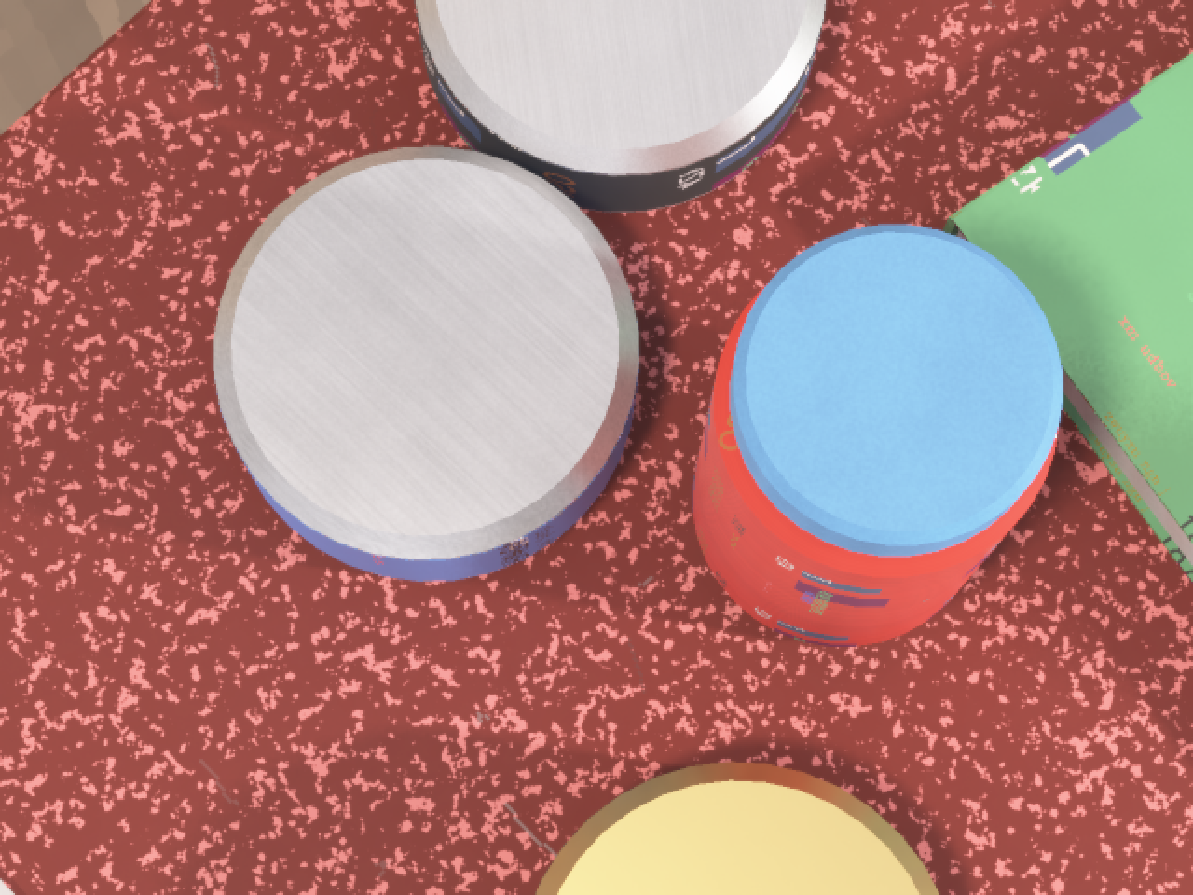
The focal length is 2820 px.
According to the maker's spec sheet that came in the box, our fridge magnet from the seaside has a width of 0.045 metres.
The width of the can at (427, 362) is 0.084 metres.
